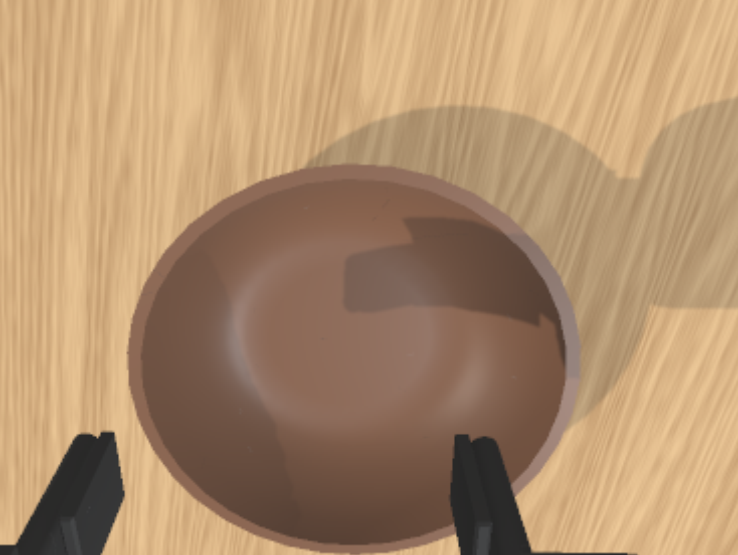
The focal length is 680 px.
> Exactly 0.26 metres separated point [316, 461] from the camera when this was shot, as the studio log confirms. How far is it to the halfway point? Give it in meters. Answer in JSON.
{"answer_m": 0.13}
